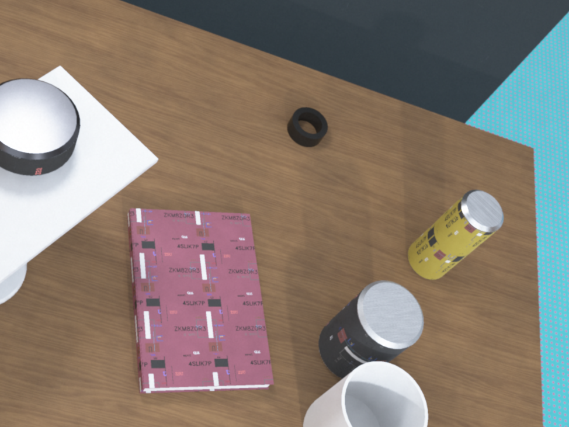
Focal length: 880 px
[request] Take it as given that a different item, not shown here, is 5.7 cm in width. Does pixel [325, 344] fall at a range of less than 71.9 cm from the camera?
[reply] no
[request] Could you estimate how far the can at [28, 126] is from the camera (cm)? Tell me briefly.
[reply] 75.3 cm or so.
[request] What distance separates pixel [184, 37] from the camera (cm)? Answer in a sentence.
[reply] The depth is 110.3 cm.
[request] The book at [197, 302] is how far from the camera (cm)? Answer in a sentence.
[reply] That's 91.3 cm.
